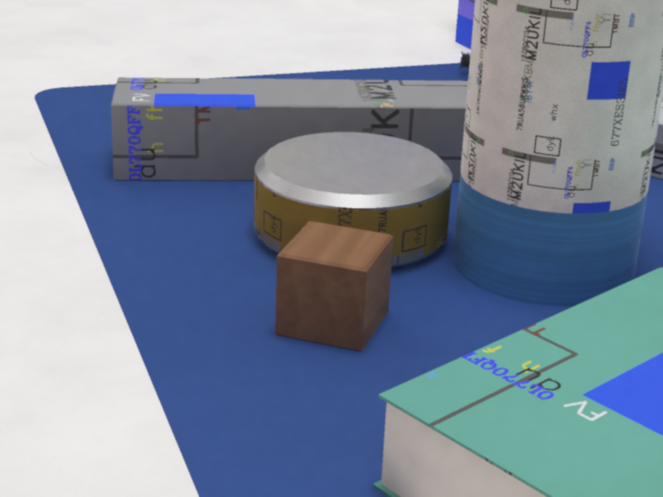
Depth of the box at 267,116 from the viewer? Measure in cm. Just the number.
58.6

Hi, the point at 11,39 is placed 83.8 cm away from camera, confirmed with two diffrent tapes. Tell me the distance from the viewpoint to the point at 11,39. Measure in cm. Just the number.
83.8

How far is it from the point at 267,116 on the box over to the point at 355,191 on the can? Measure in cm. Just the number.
10.7

